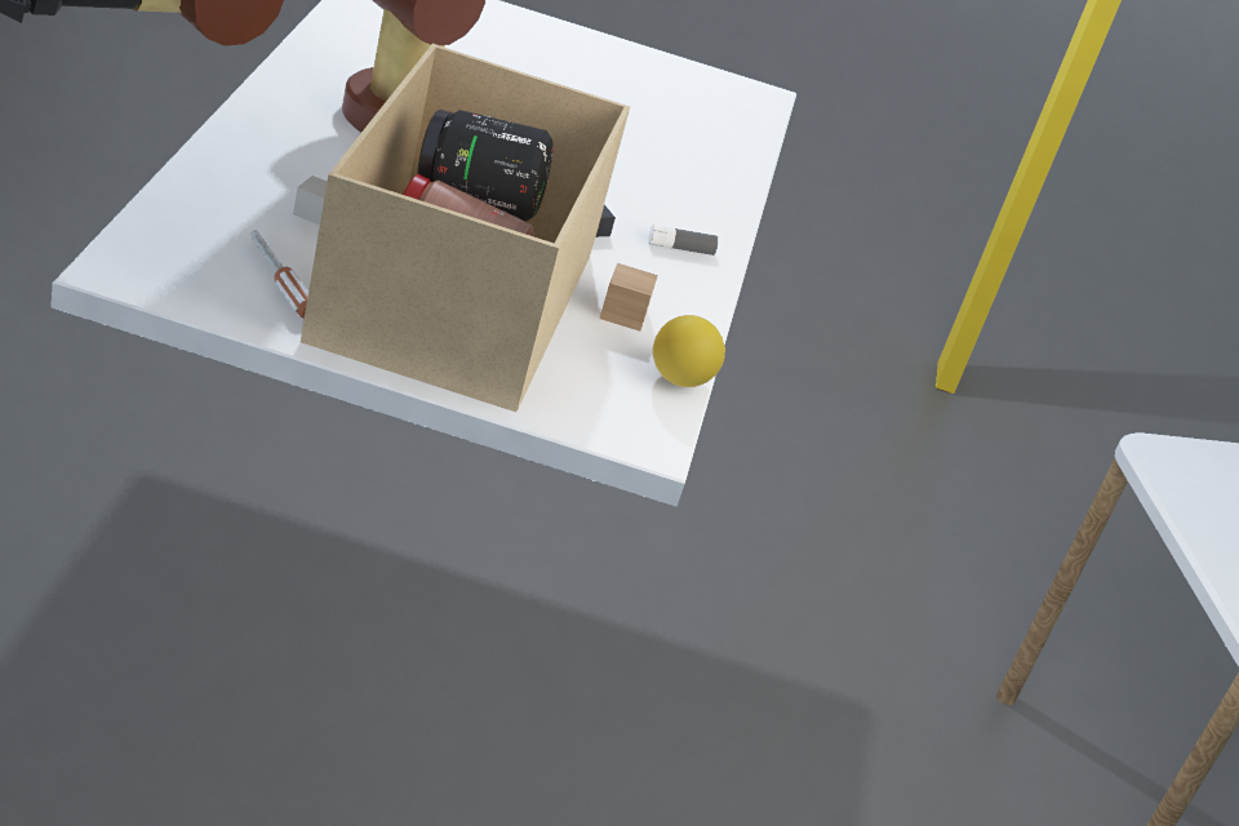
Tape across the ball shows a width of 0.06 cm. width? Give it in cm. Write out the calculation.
0.06 cm can't be right, so I'll go by the picture.
Distance: about 164.7 cm
Opposite edges: (653, 351), (724, 351)
Apparent size = 724 - 653 = 71 px
Focal length: about 1820 px
Physical size = distance * apparent size / focal length = 164.7 * 71 / 1820 = 6.4 cm
